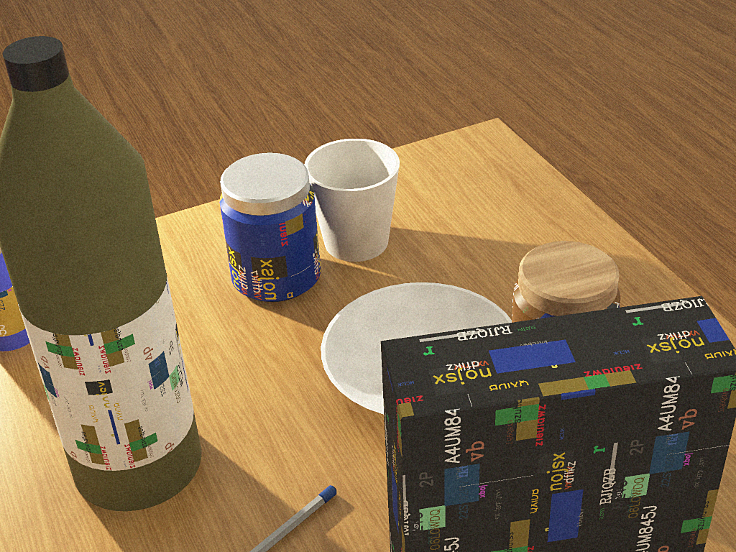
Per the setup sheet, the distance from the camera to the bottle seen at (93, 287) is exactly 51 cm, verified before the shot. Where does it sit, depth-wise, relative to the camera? That's given as 51 cm.
